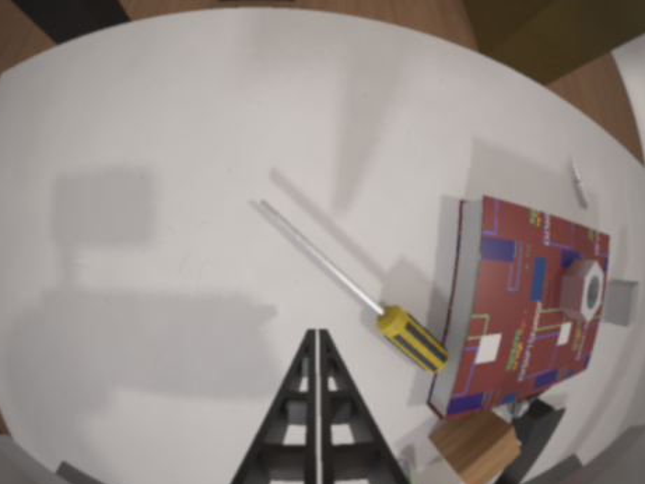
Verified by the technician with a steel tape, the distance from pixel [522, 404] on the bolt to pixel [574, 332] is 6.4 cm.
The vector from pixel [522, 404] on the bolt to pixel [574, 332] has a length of 6.4 cm.
